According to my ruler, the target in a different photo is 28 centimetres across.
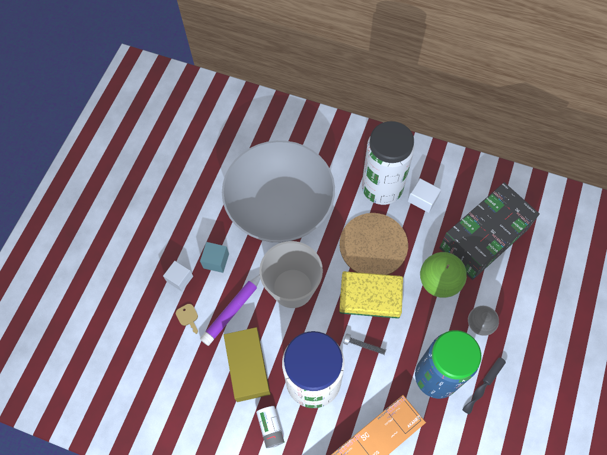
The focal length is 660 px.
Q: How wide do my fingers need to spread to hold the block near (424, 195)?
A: 4 centimetres
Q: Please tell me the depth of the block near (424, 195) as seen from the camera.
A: 102 centimetres
